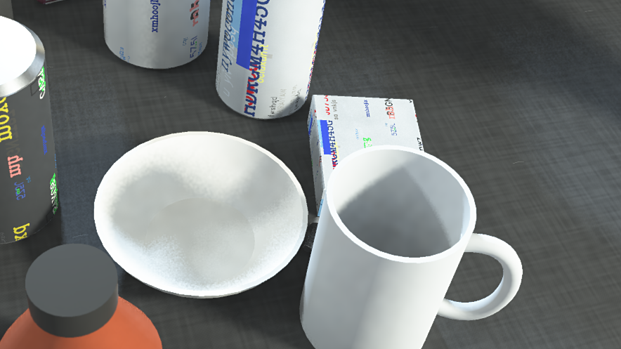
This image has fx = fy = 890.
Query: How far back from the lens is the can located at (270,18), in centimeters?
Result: 54.8 cm
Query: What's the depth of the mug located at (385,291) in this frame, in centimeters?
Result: 43.9 cm
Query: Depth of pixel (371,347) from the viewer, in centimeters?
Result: 47.8 cm
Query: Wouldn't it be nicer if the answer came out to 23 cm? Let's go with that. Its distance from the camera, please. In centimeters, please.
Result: 47.8 cm
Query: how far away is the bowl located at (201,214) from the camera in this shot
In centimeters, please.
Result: 55.1 cm
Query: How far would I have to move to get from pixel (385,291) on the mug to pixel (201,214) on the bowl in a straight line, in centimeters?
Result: 15.7 cm
